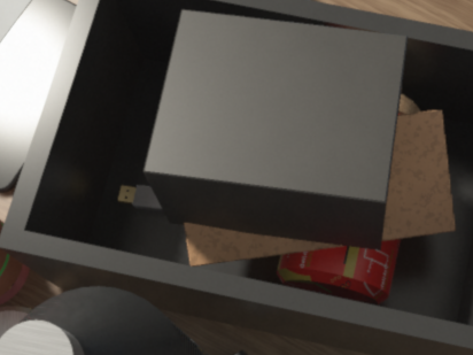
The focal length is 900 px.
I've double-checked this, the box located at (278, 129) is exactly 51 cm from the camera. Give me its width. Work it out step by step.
Distance from the camera ≈ 51.0 cm (given)
Edges: (158, 112), (394, 143)
Size in pixels = √((394 − 158)² + (143 − 112)²) = 238 px
Real size = distance from the camera × size in pixels ÷ focal length = 51.0 × 238 ÷ 900 = 13.5 cm
